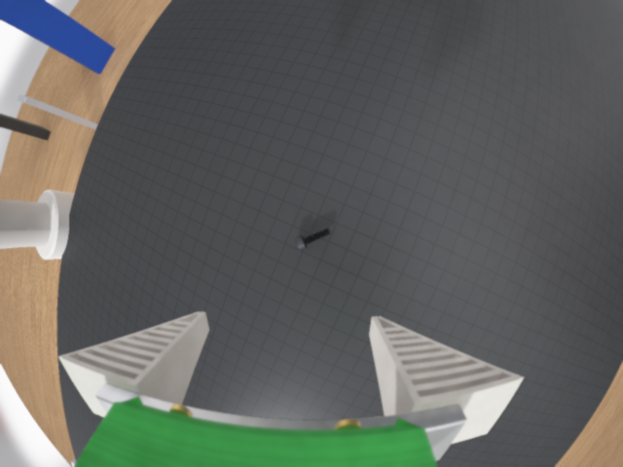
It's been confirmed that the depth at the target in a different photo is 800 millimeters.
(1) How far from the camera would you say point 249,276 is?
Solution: It's roughly 190 millimeters from the lens.
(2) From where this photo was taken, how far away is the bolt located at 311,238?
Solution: I'd estimate 176 millimeters.
